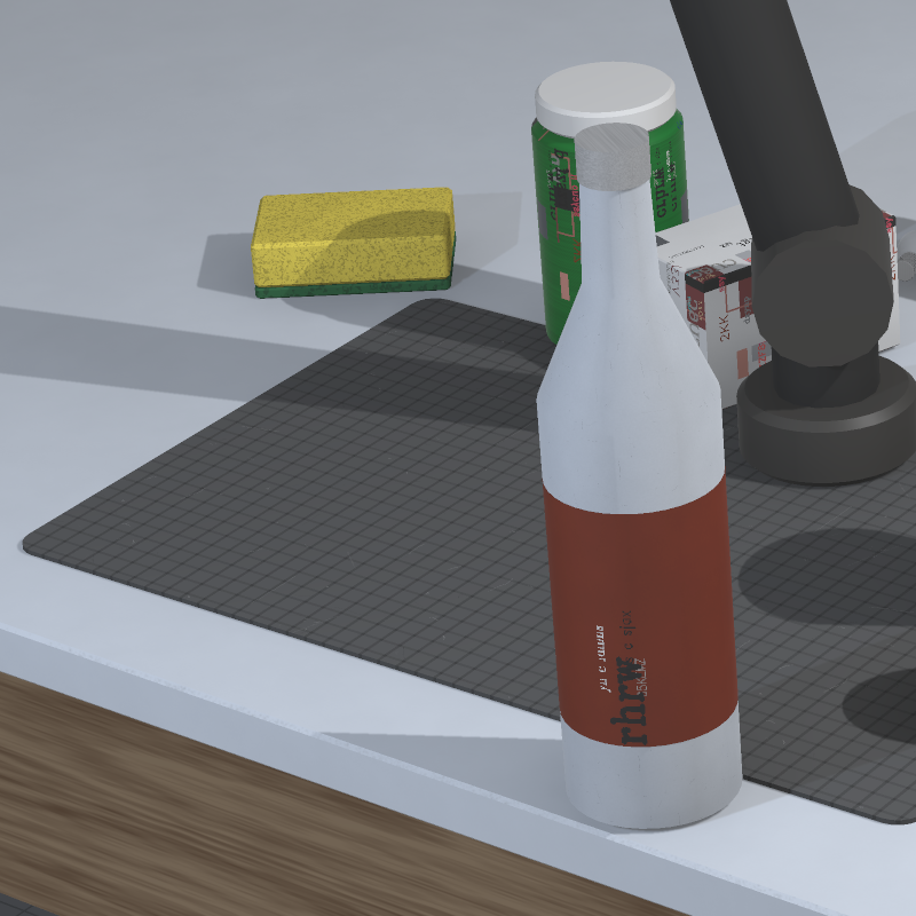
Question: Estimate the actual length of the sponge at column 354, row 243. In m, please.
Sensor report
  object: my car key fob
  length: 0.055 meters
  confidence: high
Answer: 0.11 meters.

